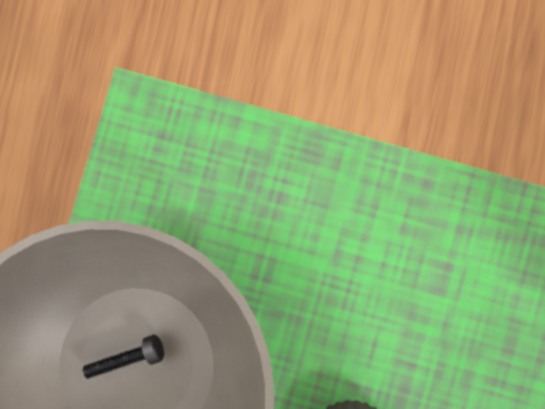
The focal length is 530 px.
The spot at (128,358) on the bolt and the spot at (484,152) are 16.8 centimetres apart.
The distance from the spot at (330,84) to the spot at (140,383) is 14.8 centimetres.
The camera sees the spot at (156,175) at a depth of 22.9 centimetres.
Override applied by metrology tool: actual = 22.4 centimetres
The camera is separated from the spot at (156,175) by 22.4 centimetres.
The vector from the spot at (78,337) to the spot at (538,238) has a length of 19.2 centimetres.
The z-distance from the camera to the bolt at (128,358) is 21 centimetres.
